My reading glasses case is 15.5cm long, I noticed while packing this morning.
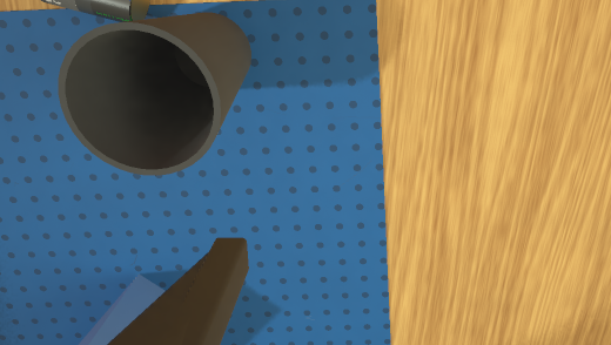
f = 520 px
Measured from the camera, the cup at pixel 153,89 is 28.9cm away.
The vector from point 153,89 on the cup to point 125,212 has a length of 11.7cm.
